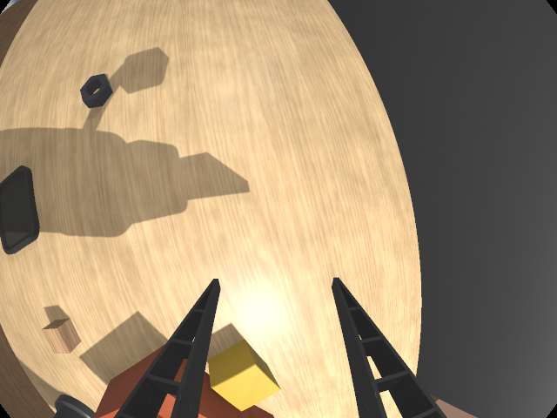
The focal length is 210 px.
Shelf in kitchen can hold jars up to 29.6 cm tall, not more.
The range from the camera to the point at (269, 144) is 24.8 cm.
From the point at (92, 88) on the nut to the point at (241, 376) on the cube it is 38 cm.
